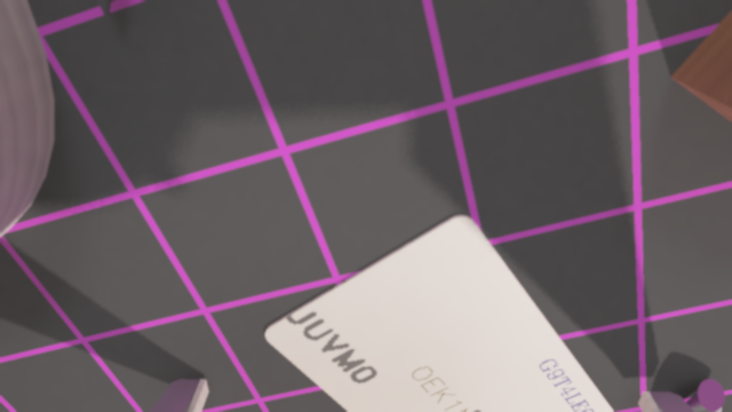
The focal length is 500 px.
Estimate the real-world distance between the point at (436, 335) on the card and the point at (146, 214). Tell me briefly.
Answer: 6.7 centimetres
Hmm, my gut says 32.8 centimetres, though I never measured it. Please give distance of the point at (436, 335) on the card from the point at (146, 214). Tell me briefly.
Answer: Around 6.7 centimetres, point to point.
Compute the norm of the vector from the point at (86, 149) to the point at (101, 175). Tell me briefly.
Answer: approx 0.6 centimetres
